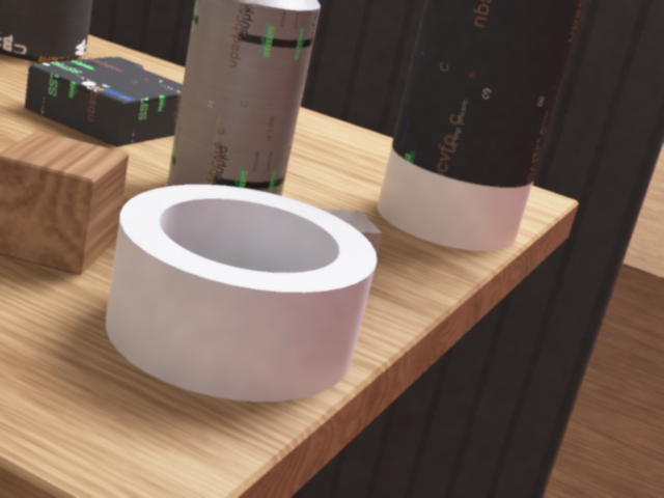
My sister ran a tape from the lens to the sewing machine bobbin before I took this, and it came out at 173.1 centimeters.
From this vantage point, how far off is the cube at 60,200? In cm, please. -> It's roughly 46.5 centimeters from the lens.
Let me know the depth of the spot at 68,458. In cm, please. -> Its depth is about 35.1 centimeters.
